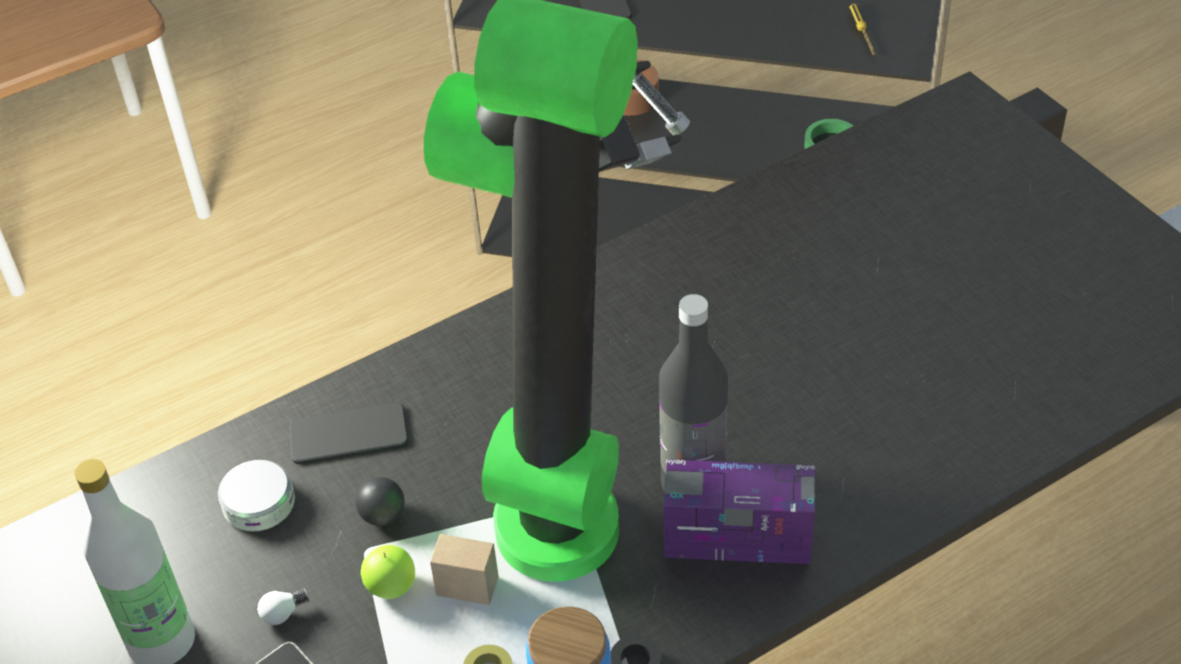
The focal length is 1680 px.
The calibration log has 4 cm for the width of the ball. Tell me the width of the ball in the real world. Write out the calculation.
Real span ~ 4.0 cm (your figure)
There's nothing to calculate: the width is 4.0 cm.
